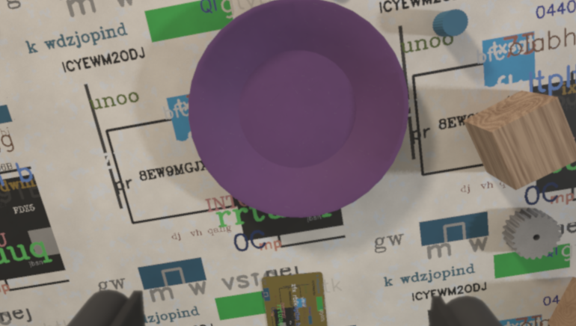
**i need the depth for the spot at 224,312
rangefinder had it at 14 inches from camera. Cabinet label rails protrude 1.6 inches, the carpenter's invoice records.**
14 inches

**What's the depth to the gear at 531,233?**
~12.8 inches

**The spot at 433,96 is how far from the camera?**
~12.4 inches

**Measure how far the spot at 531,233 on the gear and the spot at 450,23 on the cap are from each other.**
~6.4 inches

